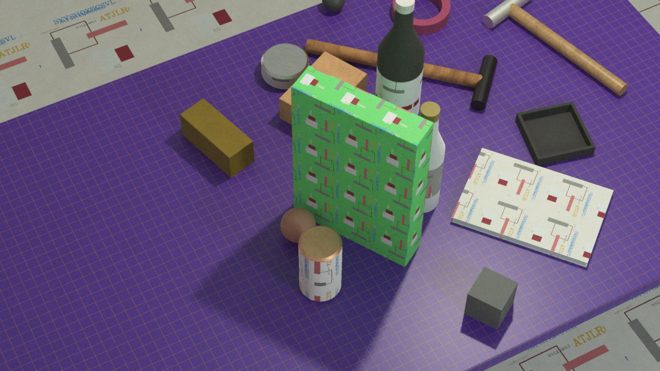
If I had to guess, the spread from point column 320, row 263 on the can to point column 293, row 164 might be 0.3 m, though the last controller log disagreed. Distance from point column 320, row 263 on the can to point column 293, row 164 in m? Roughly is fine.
The distance is about 0.2 m.

